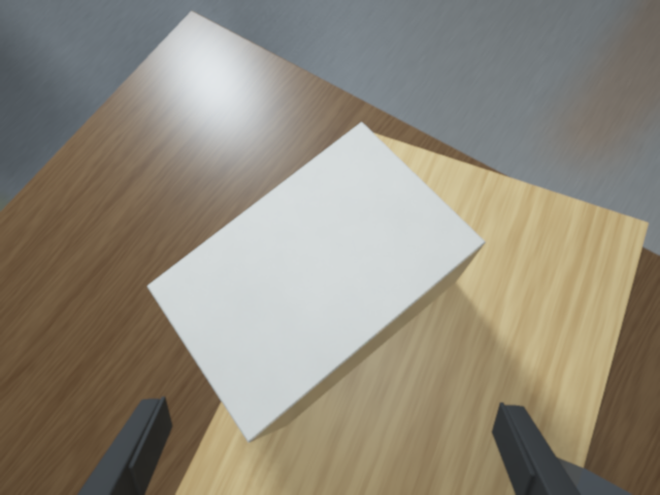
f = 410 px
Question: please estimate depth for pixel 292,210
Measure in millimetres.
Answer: about 226 mm

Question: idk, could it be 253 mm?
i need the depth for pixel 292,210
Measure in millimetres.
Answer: about 226 mm

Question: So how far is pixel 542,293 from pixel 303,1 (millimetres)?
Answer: about 1450 mm

